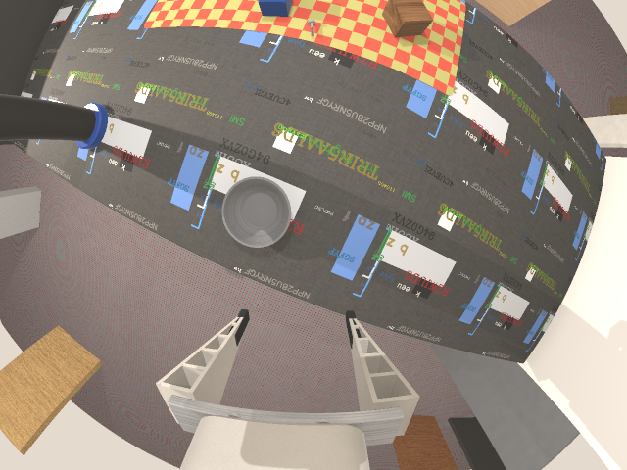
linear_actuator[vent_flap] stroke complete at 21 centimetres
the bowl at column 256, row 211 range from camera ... 34.3 centimetres
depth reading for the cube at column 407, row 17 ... 23.2 centimetres
